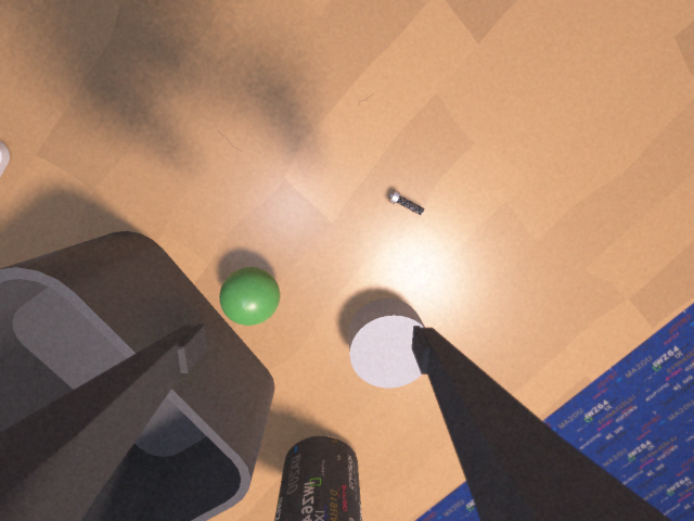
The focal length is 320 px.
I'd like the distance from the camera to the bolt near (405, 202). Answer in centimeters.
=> Its depth is about 21.4 centimeters.
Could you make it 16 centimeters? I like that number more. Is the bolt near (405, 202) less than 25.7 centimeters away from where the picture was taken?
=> Yes
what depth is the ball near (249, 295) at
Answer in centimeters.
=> Around 19.7 centimeters.
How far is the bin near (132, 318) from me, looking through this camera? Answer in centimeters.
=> Around 17 centimeters.
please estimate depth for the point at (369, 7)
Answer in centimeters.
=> Approximately 18.6 centimeters.
